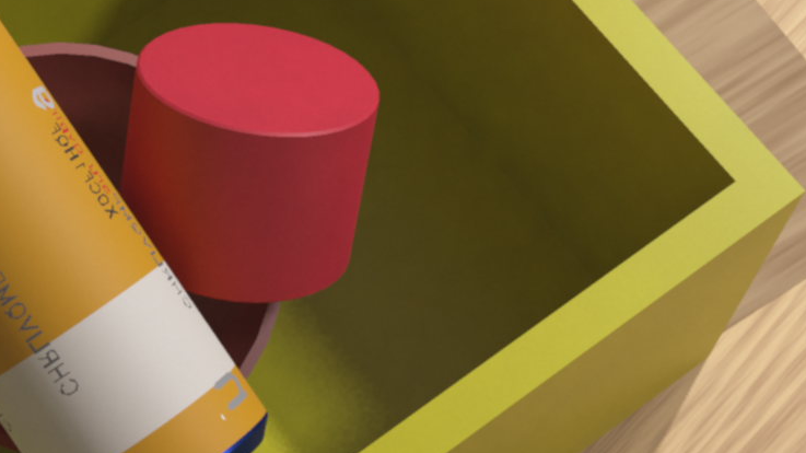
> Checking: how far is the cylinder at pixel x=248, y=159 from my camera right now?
0.536m
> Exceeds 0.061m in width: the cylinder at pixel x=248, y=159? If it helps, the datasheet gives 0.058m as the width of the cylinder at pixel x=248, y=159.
no
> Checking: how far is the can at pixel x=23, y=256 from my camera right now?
0.518m
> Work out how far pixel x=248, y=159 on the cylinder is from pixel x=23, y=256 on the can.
0.058m
